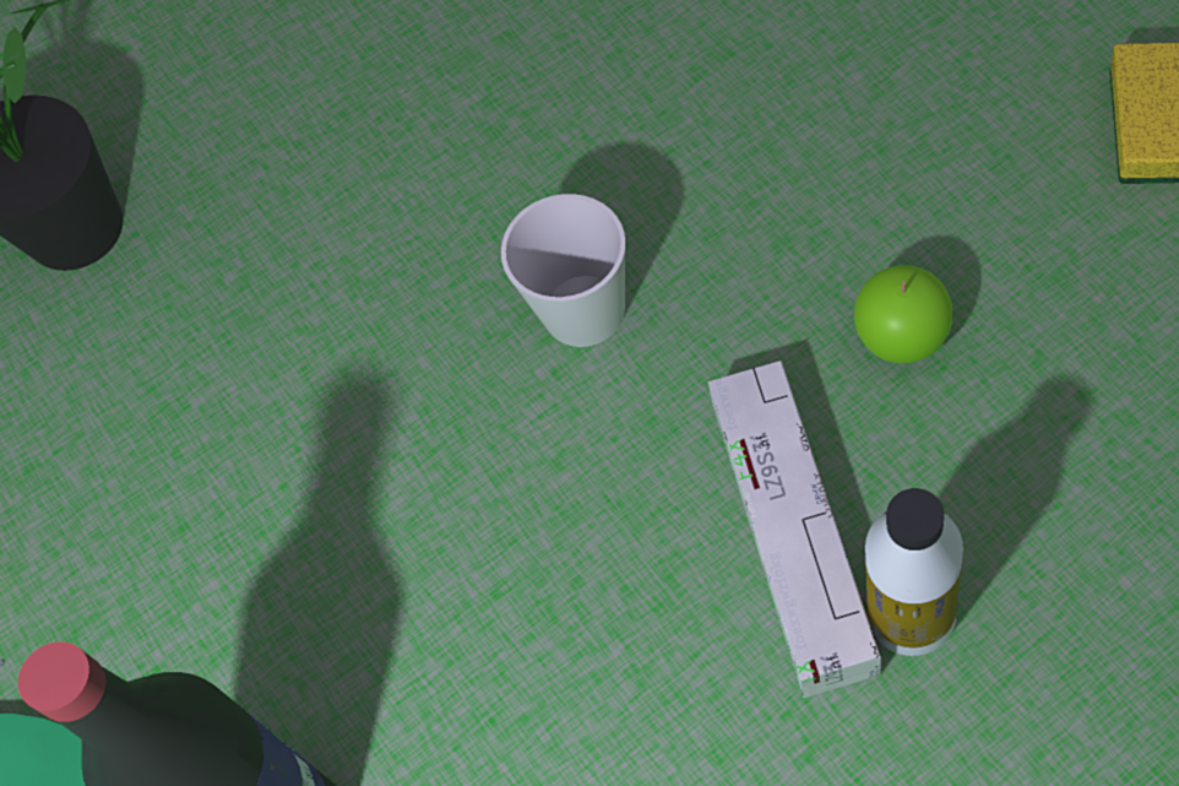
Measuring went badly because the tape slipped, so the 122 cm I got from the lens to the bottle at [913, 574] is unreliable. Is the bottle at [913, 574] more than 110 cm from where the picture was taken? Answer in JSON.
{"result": false}

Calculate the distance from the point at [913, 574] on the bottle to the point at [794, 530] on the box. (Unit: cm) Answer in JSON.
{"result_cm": 12}

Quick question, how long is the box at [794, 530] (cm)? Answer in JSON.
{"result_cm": 20}

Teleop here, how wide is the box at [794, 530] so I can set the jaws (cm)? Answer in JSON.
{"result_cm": 5}

